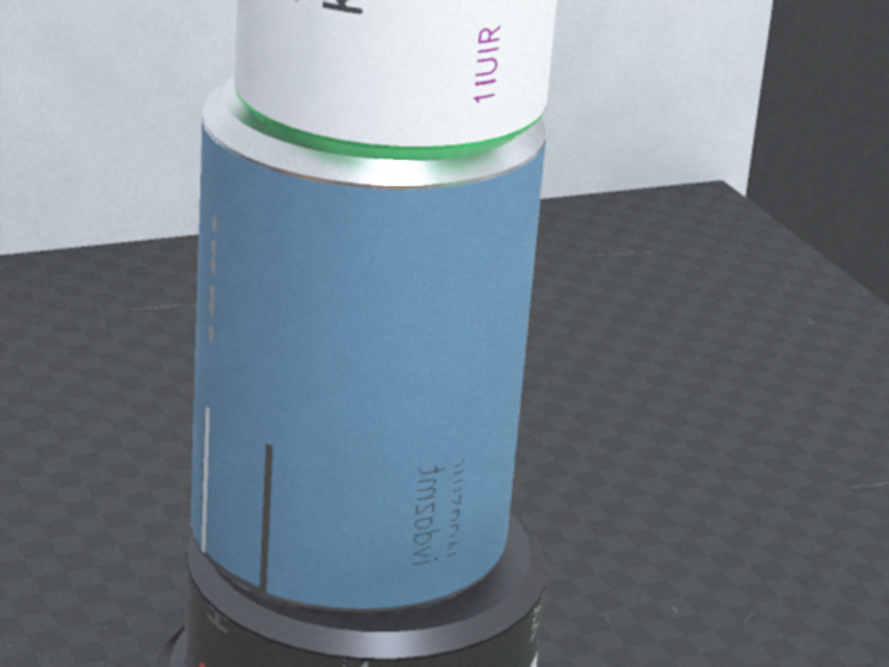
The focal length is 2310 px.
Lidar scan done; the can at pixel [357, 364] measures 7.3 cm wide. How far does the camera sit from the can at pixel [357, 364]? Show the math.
Real size ≈ 7.3 cm (given)
Edges: (195, 337), (523, 369)
Apparent size = √((523 - 195)² + (369 - 337)²) = 330 px
Depth = focal length × real size / apparent size = 2310 × 7.3 / 330 = 51.1 cm
